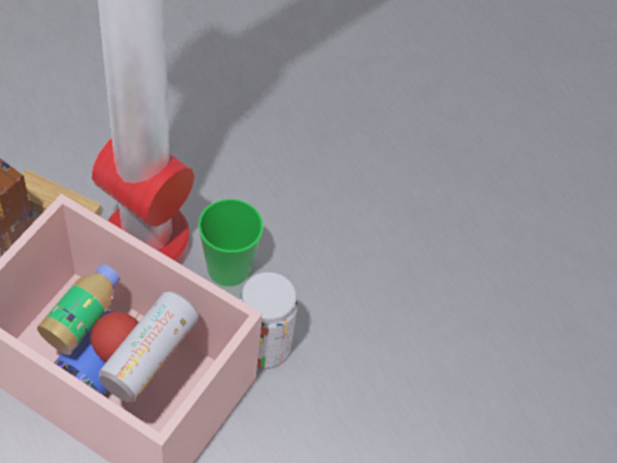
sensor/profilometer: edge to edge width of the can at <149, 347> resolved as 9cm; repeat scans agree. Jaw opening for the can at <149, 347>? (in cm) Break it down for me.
True size = 9.0 cm (from the question)
There's nothing to calculate: the width is 9.0 cm.
